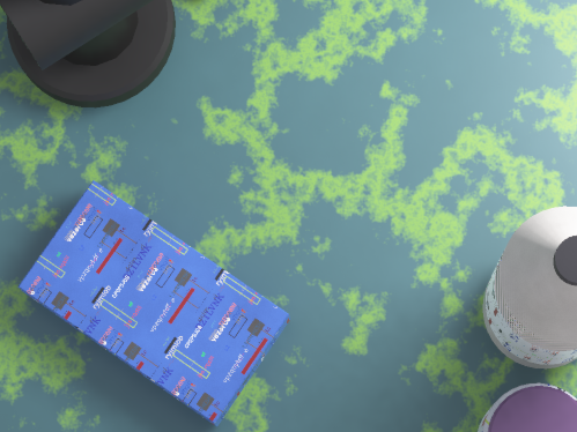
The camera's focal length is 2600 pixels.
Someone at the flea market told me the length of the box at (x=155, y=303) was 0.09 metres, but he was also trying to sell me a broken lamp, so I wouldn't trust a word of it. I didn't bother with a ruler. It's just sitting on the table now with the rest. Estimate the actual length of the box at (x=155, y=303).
0.18 metres
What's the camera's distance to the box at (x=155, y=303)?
1.89 metres
